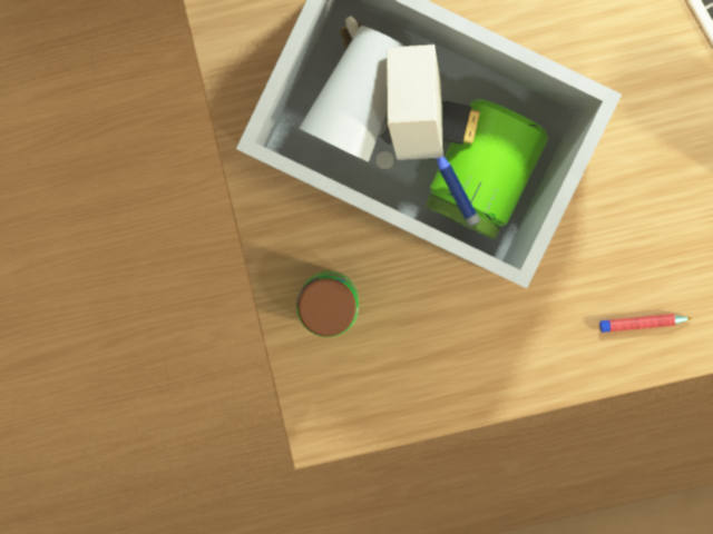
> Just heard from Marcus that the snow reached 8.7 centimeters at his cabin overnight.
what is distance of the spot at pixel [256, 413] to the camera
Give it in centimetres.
Around 244 centimeters.
